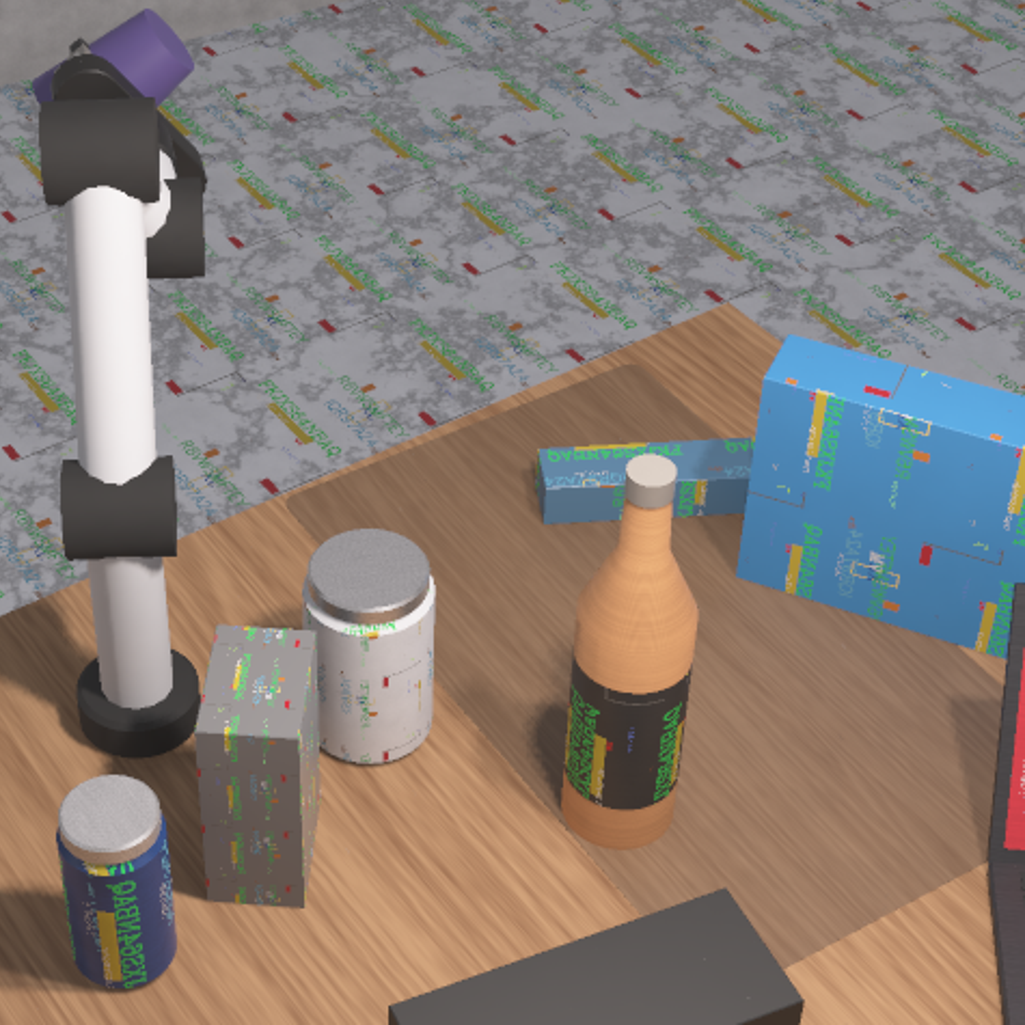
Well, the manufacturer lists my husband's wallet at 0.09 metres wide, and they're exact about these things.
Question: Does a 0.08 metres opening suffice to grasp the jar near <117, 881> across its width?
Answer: Yes

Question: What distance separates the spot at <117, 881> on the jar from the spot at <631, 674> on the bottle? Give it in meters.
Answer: The distance is about 0.34 metres.

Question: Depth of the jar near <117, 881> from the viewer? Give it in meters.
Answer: About 1.38 metres from the camera.

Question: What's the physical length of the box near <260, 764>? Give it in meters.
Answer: I'd say 0.19 metres.

